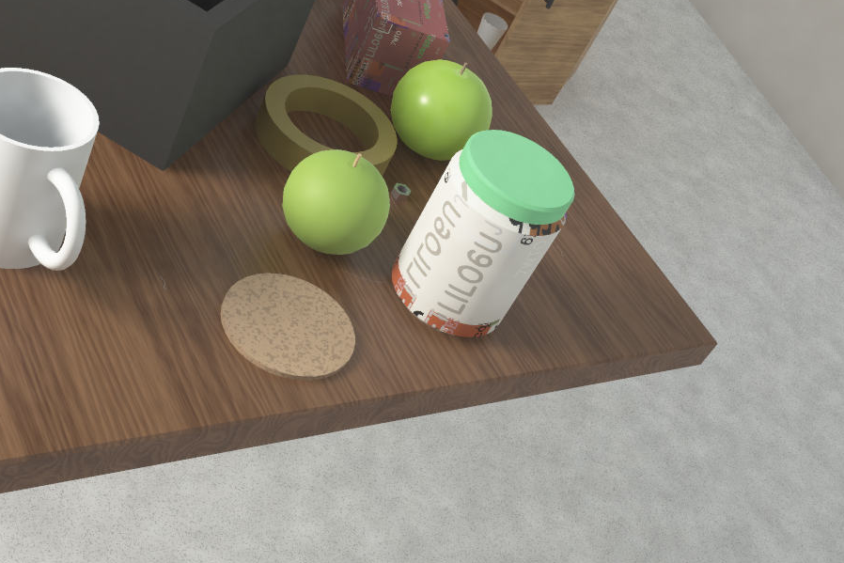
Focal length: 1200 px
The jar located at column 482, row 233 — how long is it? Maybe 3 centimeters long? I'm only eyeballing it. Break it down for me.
Distance ≈ 81.7 cm
Edge pixels: (432, 327), (534, 142)
Size in pixels = √((534 - 432)² + (327 - 142)²) = 211 px
True size = distance · size in pixels / focal length = 81.7 · 211 / 1200 = 14.4 cm
